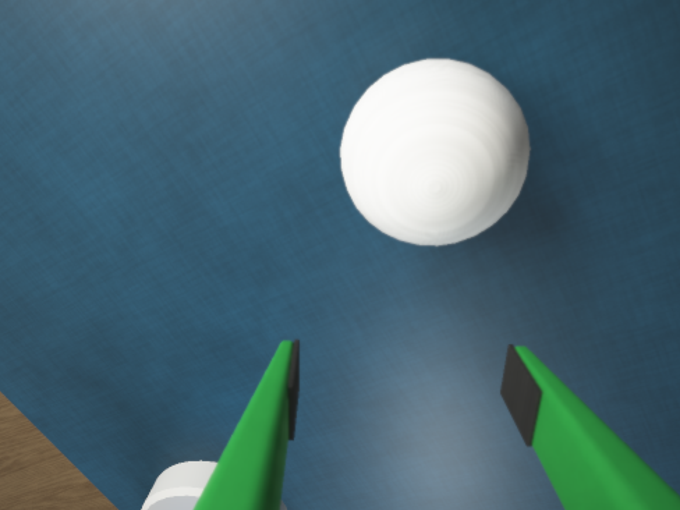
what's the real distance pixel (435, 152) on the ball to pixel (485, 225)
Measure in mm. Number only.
30
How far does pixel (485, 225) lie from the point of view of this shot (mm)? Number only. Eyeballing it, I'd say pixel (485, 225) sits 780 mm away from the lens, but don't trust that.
137
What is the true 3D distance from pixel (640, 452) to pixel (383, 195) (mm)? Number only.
196
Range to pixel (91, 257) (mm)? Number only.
222
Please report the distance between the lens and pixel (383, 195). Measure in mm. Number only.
130
